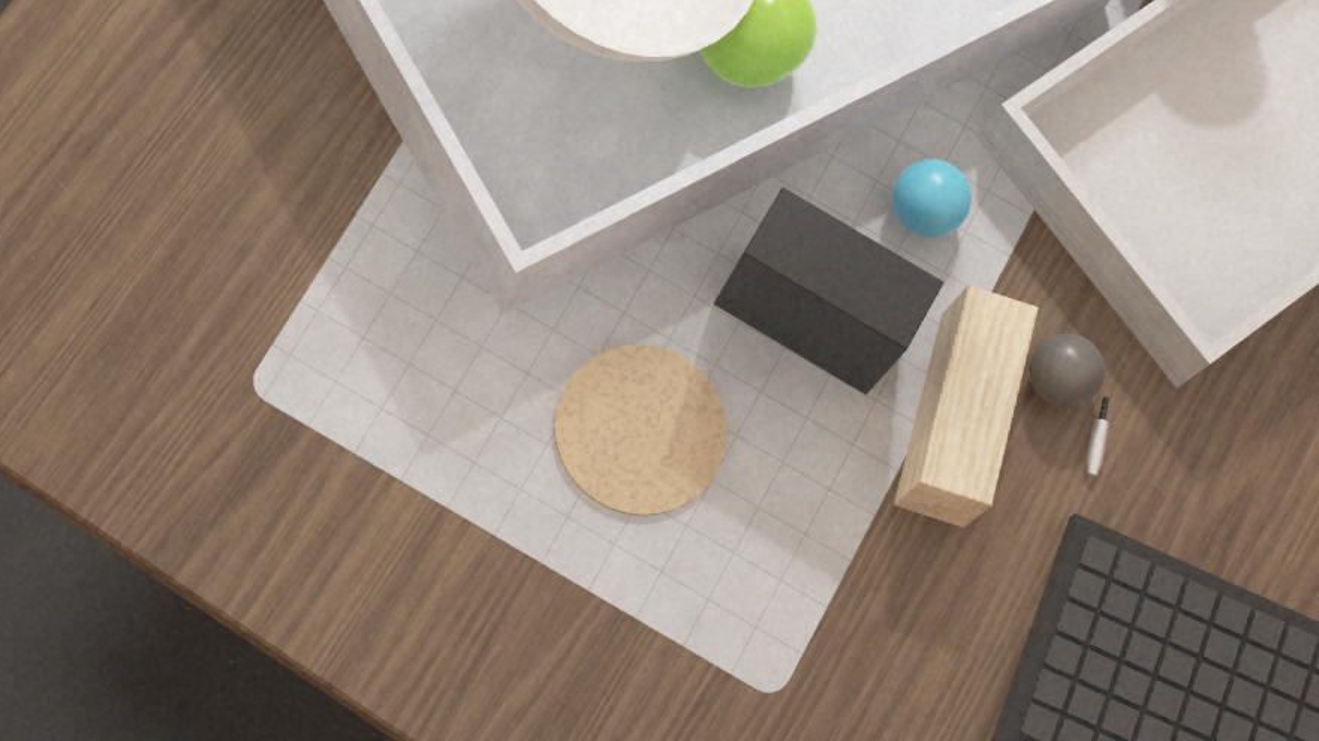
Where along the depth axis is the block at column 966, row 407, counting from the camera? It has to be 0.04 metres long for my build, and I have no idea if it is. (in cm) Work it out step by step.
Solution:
Physical span ≈ 12.1 cm
Endpoints: (939, 519), (995, 294)
Apparent span = √((995 - 939)² + (519 - 294)²) = 232 px
Focal length ≈ 2410 px
Distance = focal length × physical span / apparent span = 2410 × 12.1 / 232 = 125.7 cm
